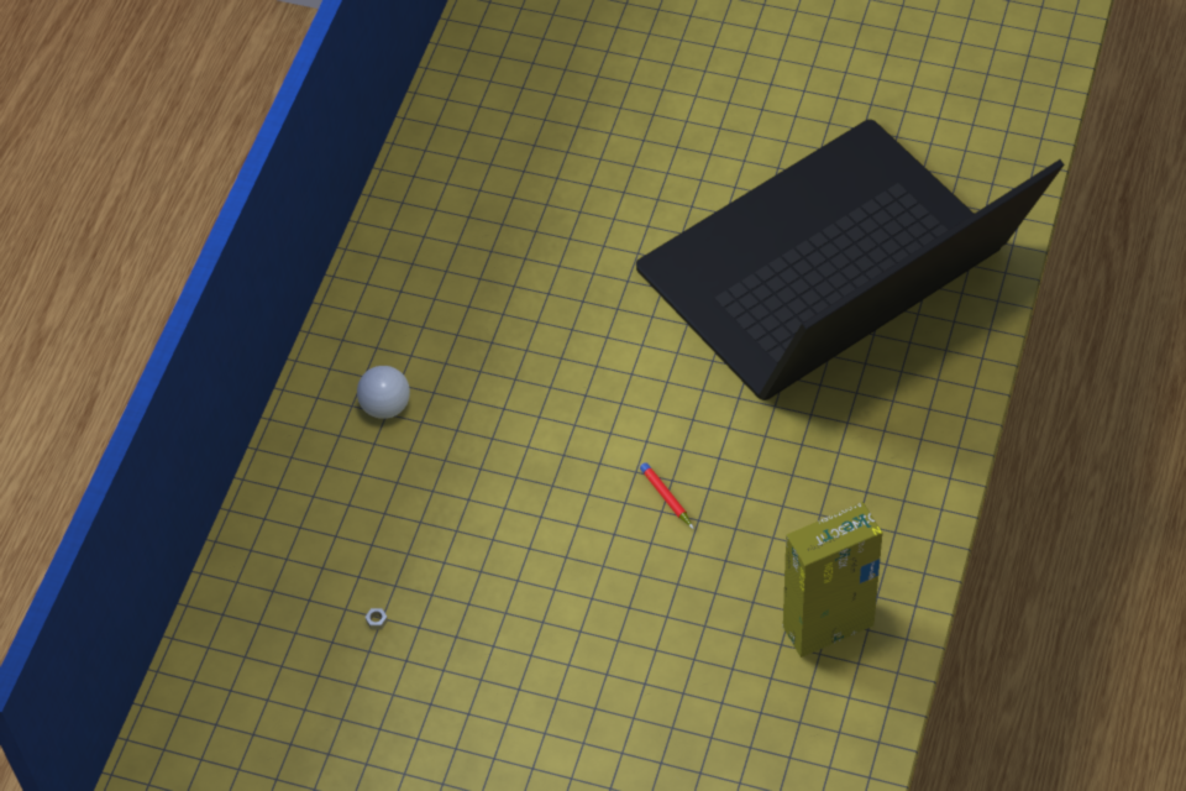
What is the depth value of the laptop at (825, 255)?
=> 2.93 m
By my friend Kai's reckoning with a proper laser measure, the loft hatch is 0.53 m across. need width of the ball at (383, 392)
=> 0.06 m
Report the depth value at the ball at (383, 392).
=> 2.8 m
